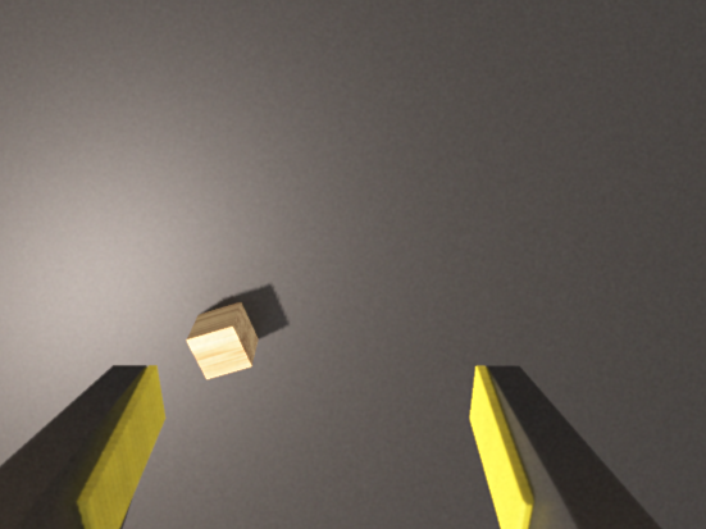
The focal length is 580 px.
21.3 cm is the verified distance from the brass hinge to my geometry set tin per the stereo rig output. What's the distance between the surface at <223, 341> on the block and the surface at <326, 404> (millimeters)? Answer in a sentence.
I'd say 109 mm.

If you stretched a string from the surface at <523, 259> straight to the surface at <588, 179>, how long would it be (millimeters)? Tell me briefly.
Around 68 mm, point to point.

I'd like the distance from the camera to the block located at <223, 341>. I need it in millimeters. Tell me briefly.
Depth: 389 mm.

